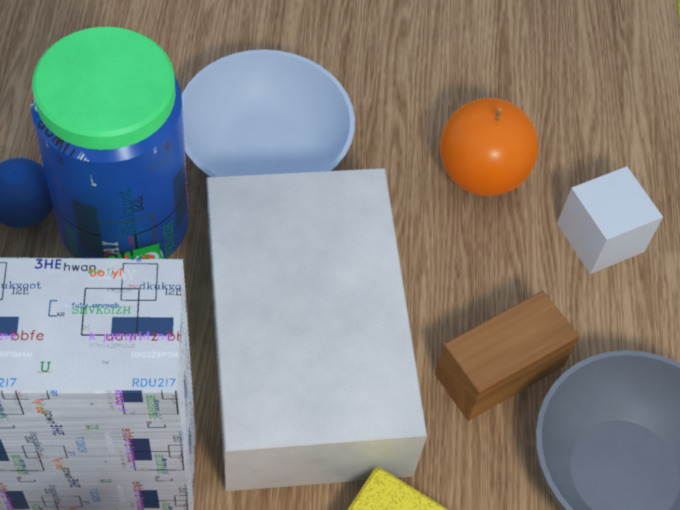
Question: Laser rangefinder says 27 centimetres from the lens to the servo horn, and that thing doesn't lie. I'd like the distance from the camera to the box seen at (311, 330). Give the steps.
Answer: Physical size ~ 17.9 cm
Edges: (306, 172), (327, 482)
Size in the image = sqrt((327 - 306)**2 + (482 - 172)**2) = 311 px
Focal length ~ 1240 px
Distance from the camera = focal length * physical size / size in the image = 1240 * 17.9 / 311 = 71.4 cm
